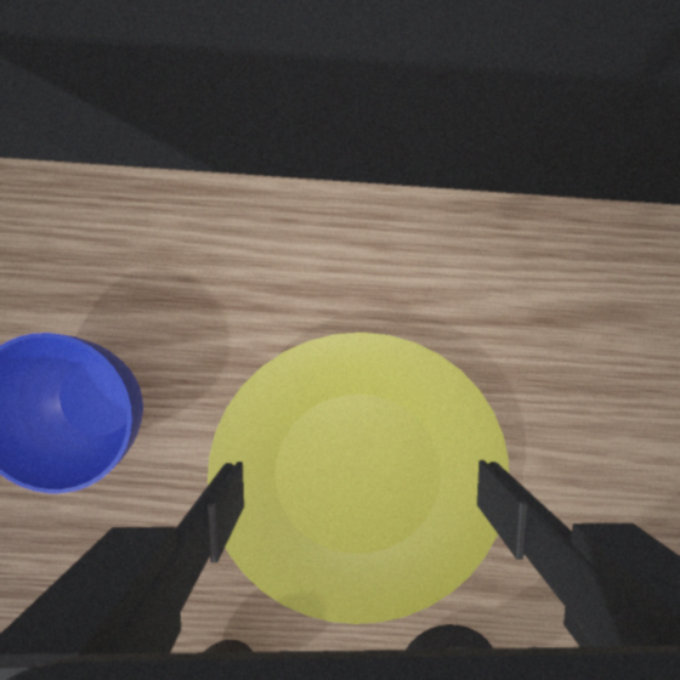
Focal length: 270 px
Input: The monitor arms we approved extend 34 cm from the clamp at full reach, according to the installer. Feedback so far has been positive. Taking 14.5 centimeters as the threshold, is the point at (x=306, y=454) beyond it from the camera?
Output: yes
